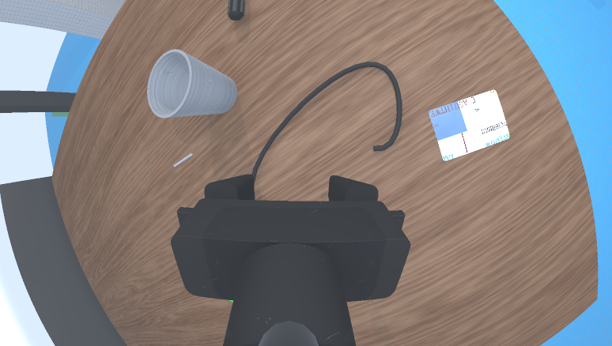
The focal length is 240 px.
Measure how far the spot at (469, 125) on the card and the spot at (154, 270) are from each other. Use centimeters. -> 56.1 cm
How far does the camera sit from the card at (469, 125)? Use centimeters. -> 20.9 cm
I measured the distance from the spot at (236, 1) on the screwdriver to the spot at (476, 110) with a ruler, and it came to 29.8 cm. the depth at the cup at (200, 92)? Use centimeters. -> 20.6 cm
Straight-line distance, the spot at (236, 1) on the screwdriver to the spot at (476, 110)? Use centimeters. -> 29.8 cm
